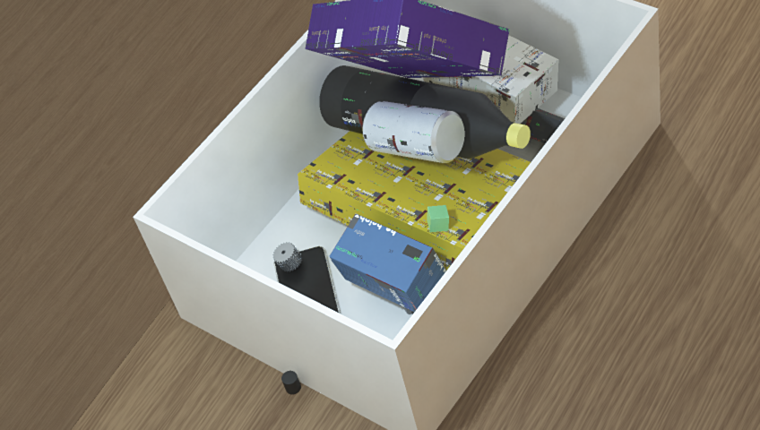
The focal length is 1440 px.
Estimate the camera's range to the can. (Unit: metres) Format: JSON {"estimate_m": 1.8}
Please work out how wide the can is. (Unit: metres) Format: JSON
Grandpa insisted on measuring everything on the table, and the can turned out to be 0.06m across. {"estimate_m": 0.06}
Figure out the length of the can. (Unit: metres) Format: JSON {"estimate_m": 0.12}
